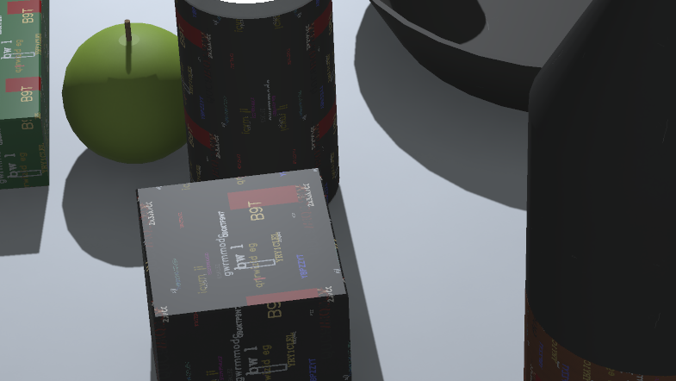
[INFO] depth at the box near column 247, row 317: 1016 mm
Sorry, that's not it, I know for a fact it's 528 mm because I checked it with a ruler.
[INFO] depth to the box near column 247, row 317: 528 mm
